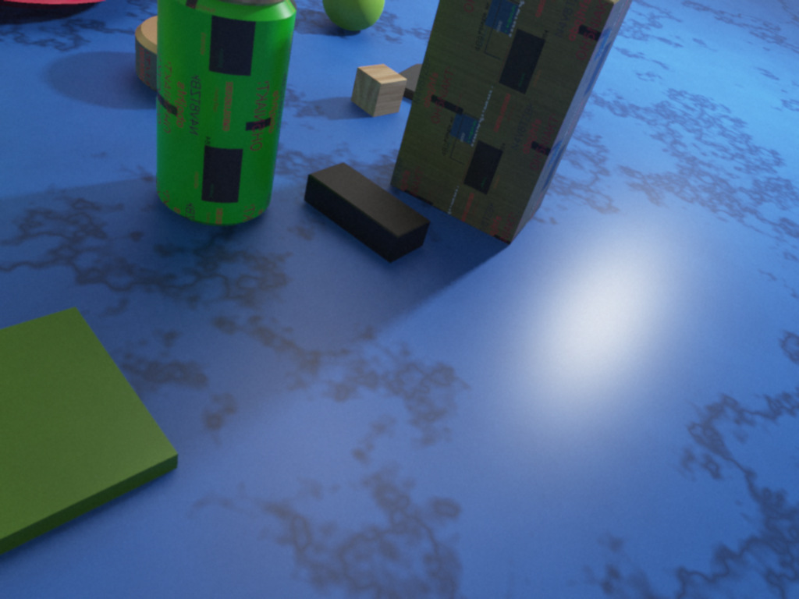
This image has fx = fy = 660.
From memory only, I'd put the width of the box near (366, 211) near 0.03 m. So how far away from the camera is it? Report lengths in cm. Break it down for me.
Actual span ≈ 3.6 cm
Edges: (349, 233), (381, 187)
Apparent span = √((381 − 349)² + (233 − 187)²) = 56 px
Depth = focal length × actual span ÷ apparent span = 660 × 3.6 ÷ 56 = 42.4 cm
